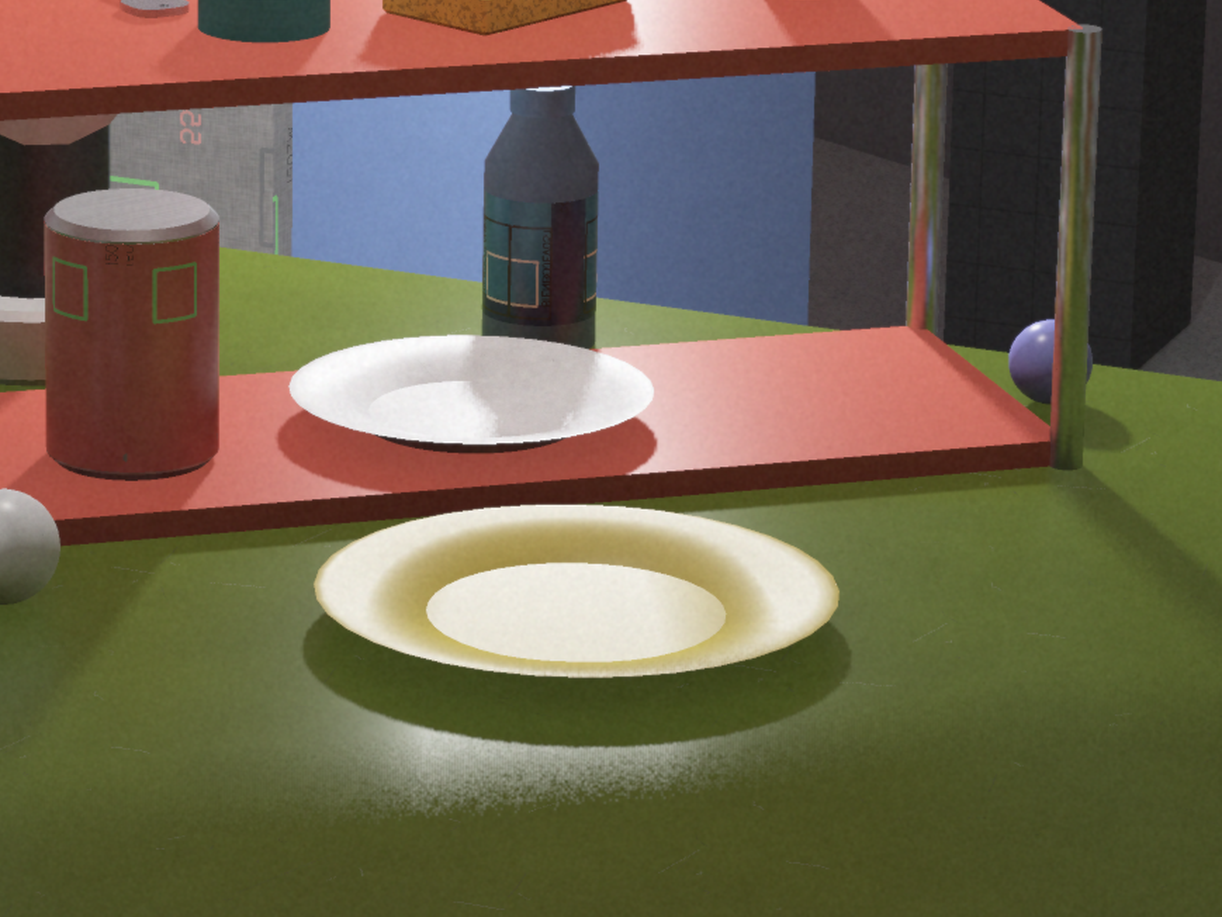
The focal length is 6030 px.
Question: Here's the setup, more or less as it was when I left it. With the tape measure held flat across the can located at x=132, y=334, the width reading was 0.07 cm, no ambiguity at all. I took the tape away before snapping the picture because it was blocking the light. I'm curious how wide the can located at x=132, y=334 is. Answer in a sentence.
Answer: I think there's been a mix-up: it looks like 0.07 m, not 0.07 cm.

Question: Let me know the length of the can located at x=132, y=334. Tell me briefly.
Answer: Maybe 0.12 m.

